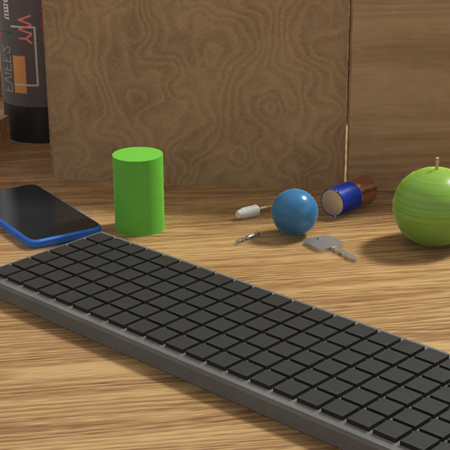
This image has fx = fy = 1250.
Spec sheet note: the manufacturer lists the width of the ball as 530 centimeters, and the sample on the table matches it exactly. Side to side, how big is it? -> That 530 centimeters doesn't fit this picture. I'd estimate 3.9 centimeters.
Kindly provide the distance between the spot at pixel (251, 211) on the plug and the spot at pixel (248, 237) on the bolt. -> Roughly 5.5 centimeters.
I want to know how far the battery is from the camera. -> Roughly 110.1 centimeters.
